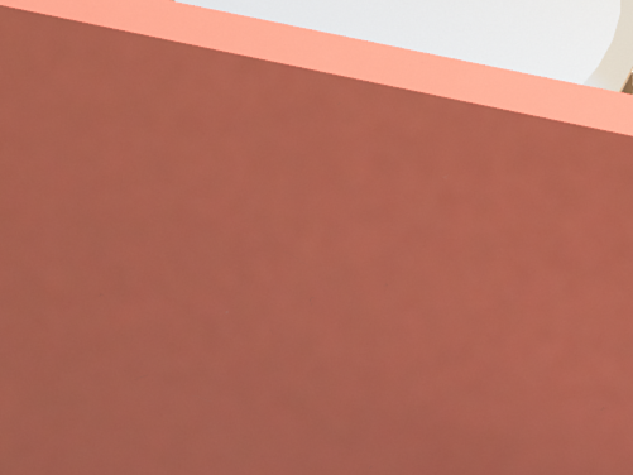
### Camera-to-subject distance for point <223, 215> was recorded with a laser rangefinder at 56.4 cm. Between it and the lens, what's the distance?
56.4 cm.

